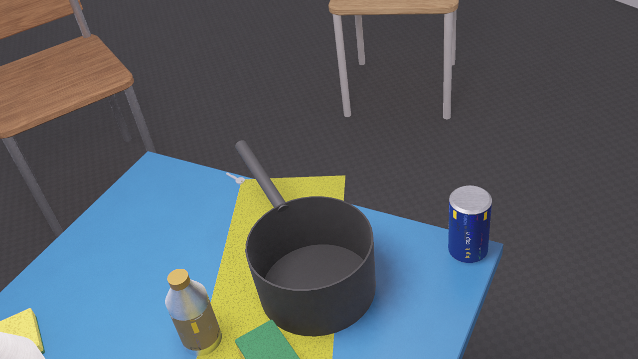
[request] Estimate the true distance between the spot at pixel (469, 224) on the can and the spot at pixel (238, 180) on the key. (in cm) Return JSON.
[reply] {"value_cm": 50.1}
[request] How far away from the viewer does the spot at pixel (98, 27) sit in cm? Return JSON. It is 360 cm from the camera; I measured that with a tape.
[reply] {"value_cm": 360}
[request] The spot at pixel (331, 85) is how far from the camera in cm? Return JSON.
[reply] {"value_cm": 287.3}
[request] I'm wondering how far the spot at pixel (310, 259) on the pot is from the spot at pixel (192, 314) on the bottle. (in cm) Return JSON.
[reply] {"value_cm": 27.4}
